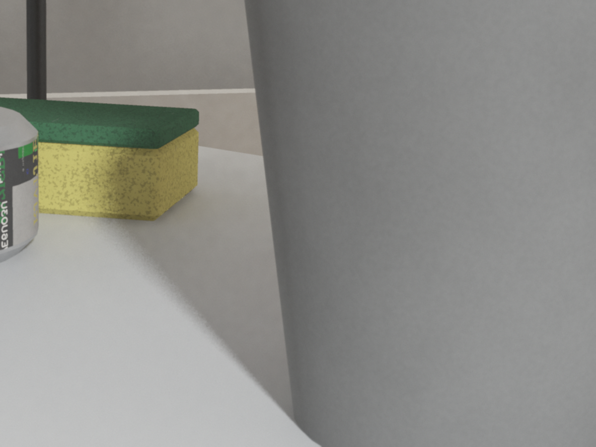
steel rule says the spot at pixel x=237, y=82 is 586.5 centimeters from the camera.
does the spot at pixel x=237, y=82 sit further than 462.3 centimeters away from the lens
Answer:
yep
